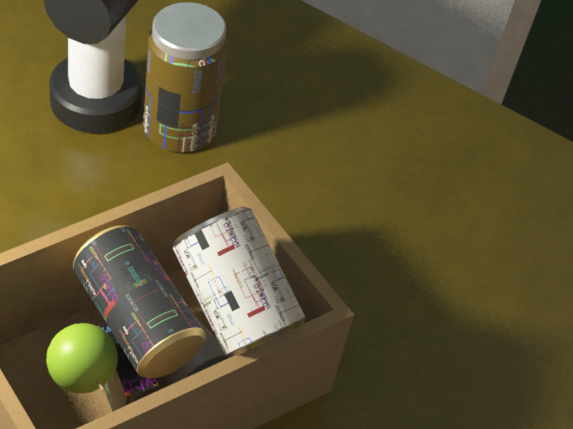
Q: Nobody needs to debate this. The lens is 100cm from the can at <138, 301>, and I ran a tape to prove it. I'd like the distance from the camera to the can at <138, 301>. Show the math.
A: Depth = 100.0 cm, as given
There's nothing to calculate: the depth is 100.0 cm.
